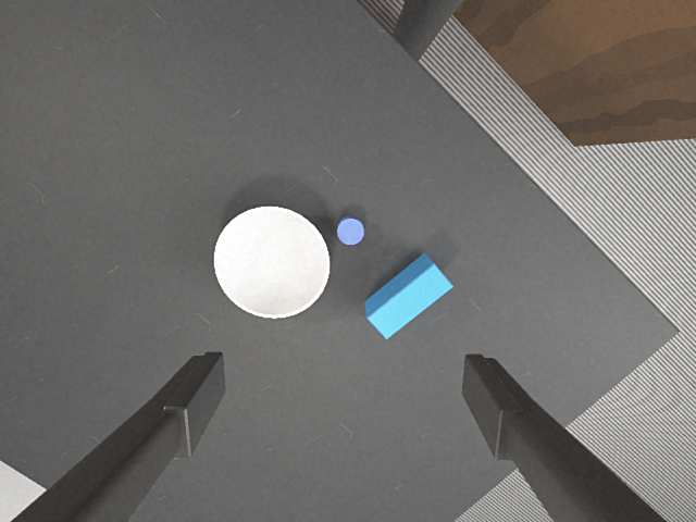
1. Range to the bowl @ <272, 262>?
I'd estimate 446 millimetres.
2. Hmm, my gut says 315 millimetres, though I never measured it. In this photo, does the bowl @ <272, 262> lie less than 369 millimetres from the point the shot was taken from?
No.
